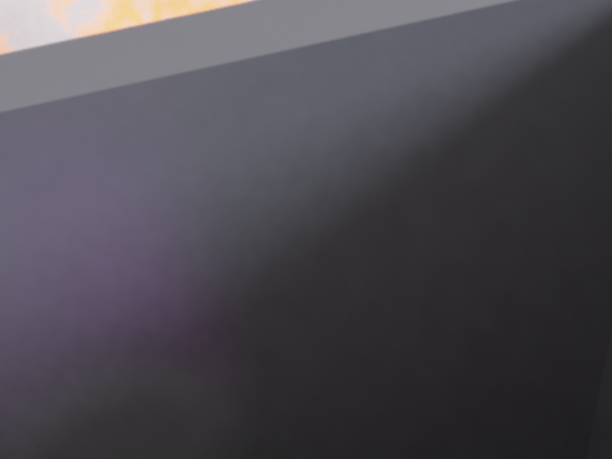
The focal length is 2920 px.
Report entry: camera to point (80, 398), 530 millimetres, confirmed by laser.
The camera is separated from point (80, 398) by 530 millimetres.
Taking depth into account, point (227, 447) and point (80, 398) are 40 millimetres apart.
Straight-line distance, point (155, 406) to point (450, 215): 67 millimetres.
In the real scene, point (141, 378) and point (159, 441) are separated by 22 millimetres, point to point.
